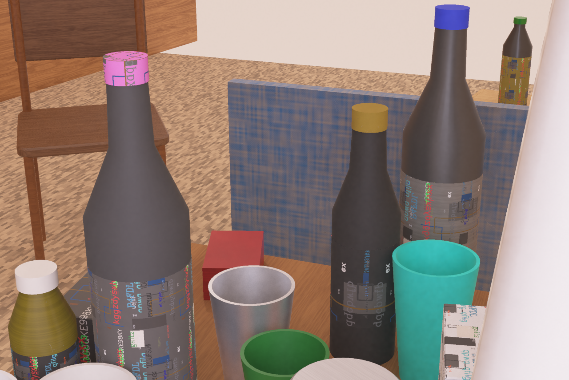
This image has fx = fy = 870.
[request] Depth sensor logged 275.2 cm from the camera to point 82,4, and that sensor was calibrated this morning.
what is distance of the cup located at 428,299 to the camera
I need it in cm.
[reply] 69.9 centimetres
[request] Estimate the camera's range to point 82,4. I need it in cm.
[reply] 275.2 centimetres
